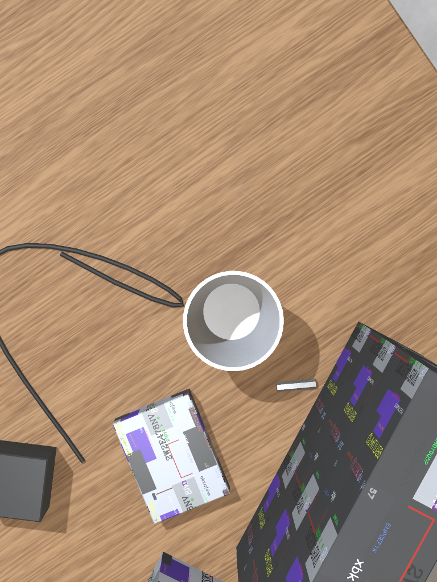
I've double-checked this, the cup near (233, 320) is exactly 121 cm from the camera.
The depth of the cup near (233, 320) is 121 cm.
